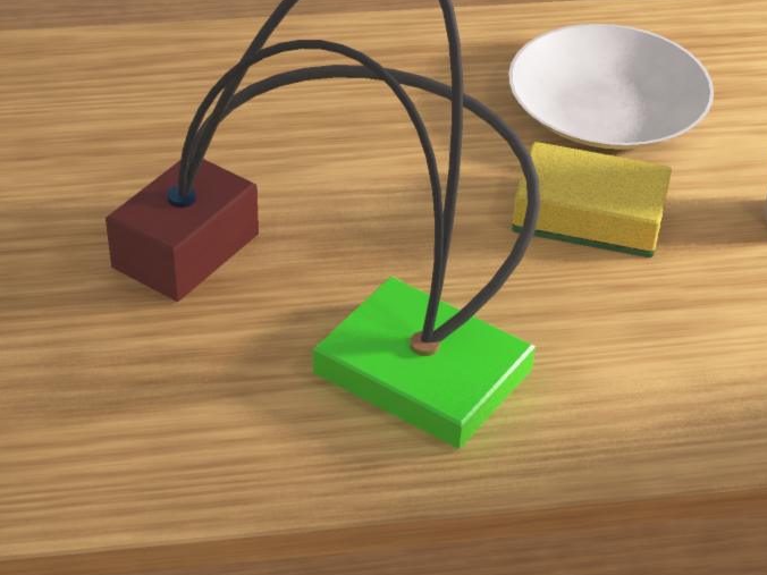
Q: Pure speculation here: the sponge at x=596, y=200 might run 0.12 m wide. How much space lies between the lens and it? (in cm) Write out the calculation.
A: Physical size ~ 9.6 cm
Endpoints: (539, 189), (662, 212)
Size in pixels = sqrt((662 - 539)**2 + (212 - 189)**2) = 125 px
Focal length ~ 1640 px
Distance from the camera = focal length * physical size / size in pixels = 1640 * 9.6 / 125 = 126.0 cm
